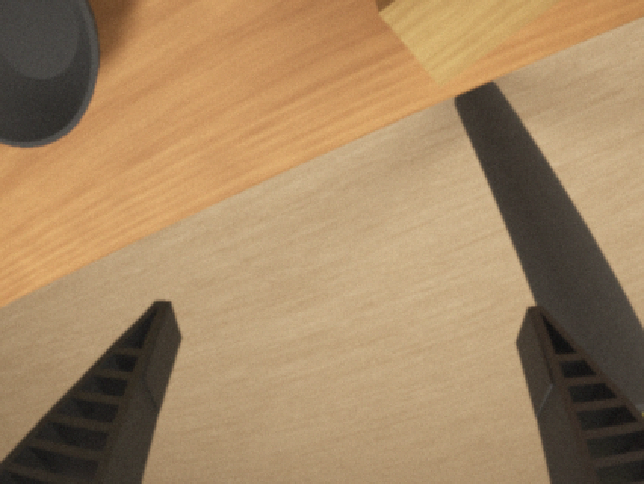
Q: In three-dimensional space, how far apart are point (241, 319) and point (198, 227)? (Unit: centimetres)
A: 29 centimeters.
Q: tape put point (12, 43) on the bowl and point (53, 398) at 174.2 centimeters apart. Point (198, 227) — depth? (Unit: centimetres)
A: 108.5 centimeters.
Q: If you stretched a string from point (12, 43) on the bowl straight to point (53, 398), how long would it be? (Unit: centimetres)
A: 174.2 centimeters.
